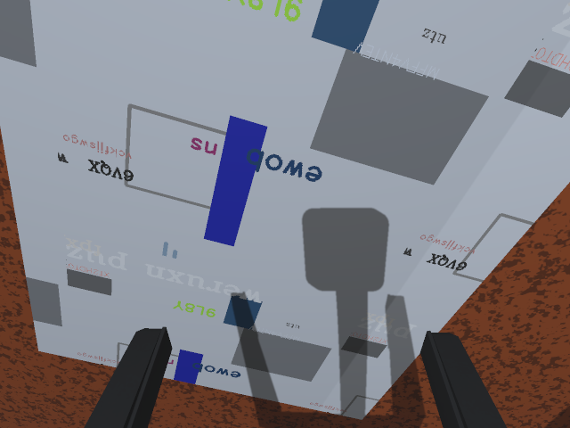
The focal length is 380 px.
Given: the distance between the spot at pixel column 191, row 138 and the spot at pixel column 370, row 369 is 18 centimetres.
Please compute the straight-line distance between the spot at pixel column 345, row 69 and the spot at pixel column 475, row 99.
5 centimetres

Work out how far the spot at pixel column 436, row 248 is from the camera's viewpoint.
18 centimetres

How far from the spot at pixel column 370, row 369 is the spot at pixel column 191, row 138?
18 centimetres

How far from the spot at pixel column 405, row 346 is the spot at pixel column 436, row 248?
8 centimetres

